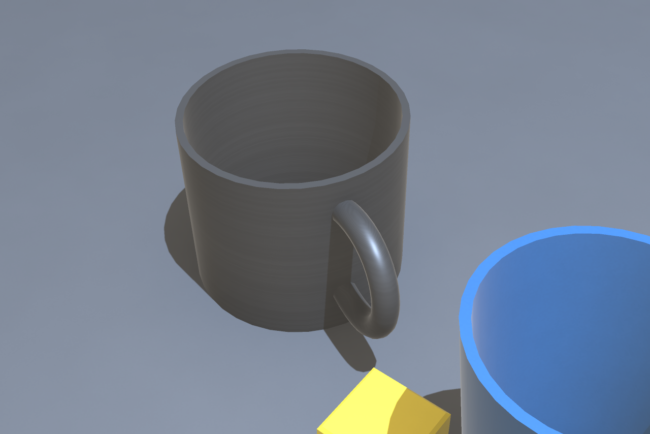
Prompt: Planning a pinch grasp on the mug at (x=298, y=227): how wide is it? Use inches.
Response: Somewhere near 3.3 inches.

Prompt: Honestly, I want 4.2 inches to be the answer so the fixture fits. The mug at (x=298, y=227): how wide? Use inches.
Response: It's about 3.3 inches across.

